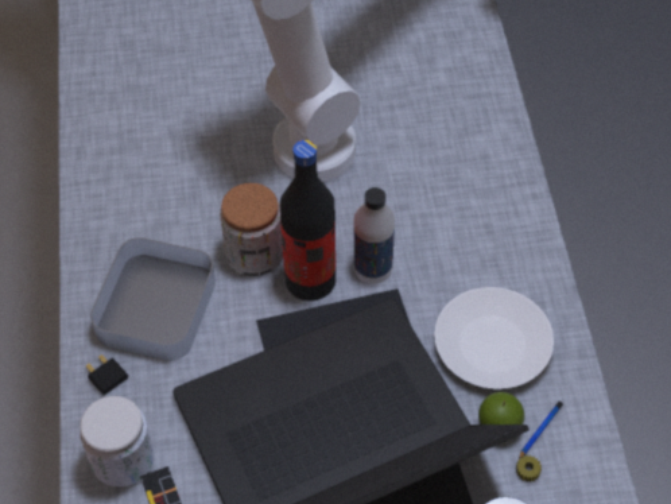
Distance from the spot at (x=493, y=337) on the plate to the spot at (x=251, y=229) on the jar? approx. 1.2 ft
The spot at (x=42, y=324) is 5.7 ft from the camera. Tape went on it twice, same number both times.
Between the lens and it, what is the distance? 5.7 ft
